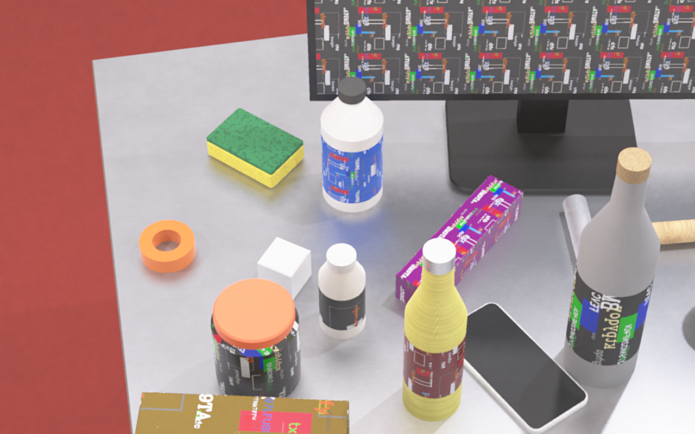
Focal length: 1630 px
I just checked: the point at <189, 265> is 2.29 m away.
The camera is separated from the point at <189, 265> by 2.29 m.
